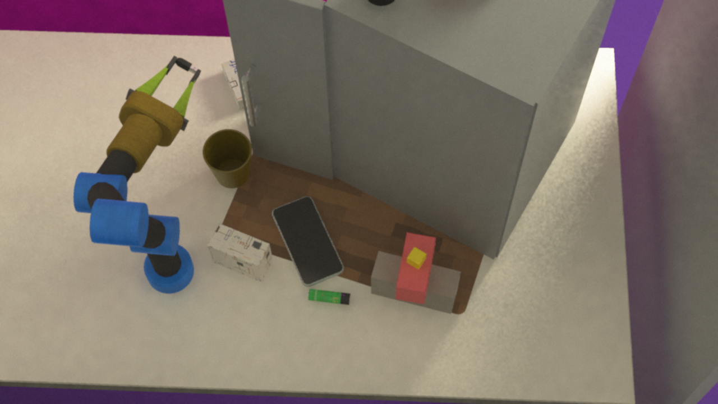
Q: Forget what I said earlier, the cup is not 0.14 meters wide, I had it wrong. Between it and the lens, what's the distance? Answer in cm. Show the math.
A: Physical span ≈ 8.0 cm
Opposite edges: (203, 158), (251, 158)
Span in pixels = 251 - 203 = 48 px
Focal length ≈ 1170 px
Distance = focal length · physical span / span in pixels = 1170 · 8.0 / 48 = 195.0 cm
